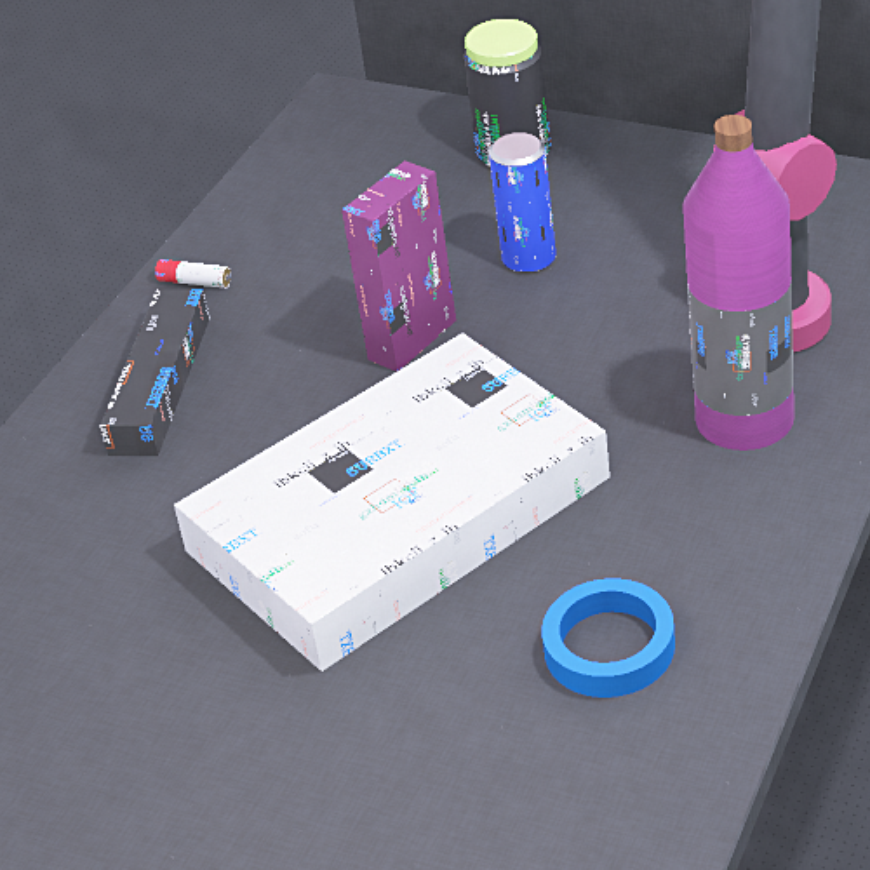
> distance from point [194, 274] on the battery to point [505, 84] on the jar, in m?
0.36
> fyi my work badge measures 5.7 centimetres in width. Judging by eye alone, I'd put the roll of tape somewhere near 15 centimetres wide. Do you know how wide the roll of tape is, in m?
0.1
